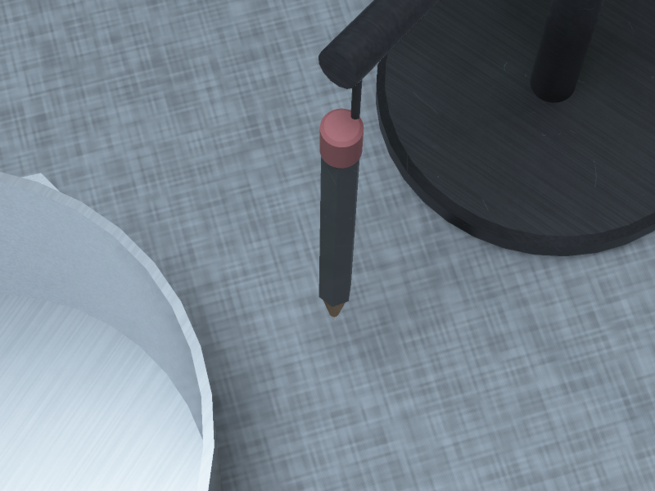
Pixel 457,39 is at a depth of 55.3 centimeters.
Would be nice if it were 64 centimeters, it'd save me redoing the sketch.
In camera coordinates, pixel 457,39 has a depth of 55.3 centimeters.
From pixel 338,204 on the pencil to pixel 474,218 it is 14.6 centimeters.
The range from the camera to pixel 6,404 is 50.5 centimeters.
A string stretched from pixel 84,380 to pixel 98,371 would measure 0.6 centimeters.
